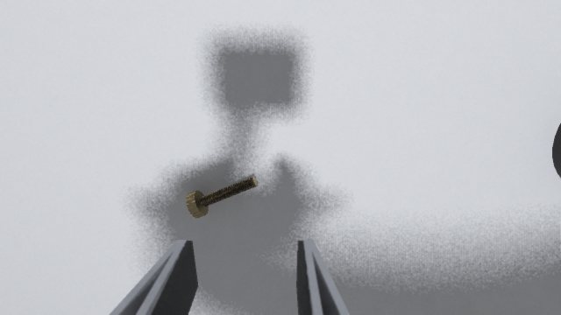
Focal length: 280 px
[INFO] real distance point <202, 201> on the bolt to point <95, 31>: 13 centimeters
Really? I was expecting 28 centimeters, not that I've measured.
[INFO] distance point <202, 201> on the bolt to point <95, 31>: 13 centimeters
